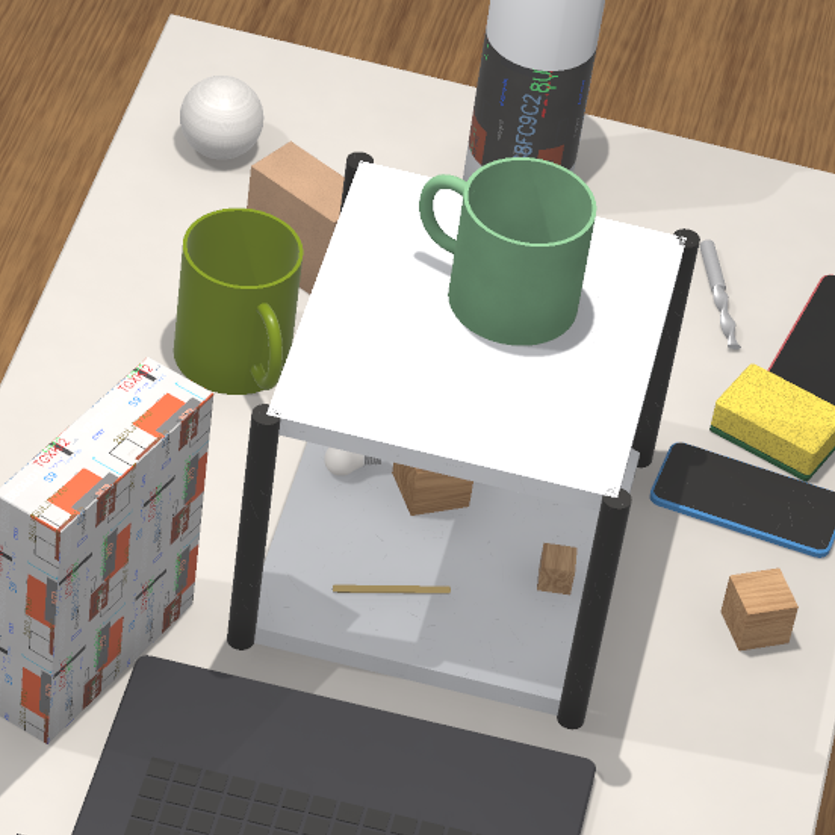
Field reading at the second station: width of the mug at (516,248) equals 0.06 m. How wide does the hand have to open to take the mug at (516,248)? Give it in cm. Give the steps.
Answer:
Actual span ≈ 6.0 cm (as stated)
So the width is 6.0 cm.
